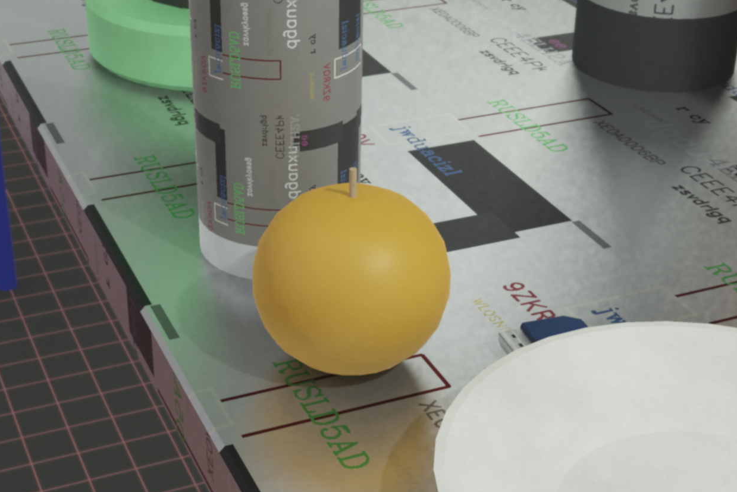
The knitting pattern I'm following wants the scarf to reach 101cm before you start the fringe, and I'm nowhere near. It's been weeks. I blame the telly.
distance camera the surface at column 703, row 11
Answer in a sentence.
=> In camera coordinates, the surface at column 703, row 11 has a depth of 69cm.
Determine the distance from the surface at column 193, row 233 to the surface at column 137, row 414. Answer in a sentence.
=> A straight line from the surface at column 193, row 233 to the surface at column 137, row 414 would be 113cm long.
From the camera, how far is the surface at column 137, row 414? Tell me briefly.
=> The depth of the surface at column 137, row 414 is 165cm.
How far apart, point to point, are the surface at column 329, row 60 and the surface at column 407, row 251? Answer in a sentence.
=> The Euclidean distance from the surface at column 329, row 60 to the surface at column 407, row 251 measures 9cm.
